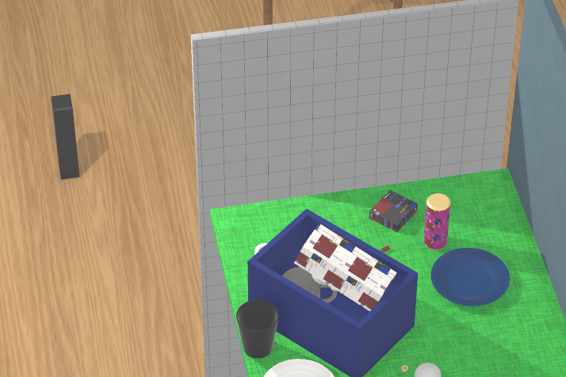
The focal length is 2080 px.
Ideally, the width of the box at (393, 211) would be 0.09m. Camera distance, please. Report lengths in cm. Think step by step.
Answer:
True size ≈ 8.3 cm
Opposite edges: (377, 202), (409, 218)
Size in pixels = √((409 − 377)² + (218 − 202)²) = 36 px
Distance = focal length × true size ÷ size in pixels = 2080 × 8.3 ÷ 36 = 479.6 cm
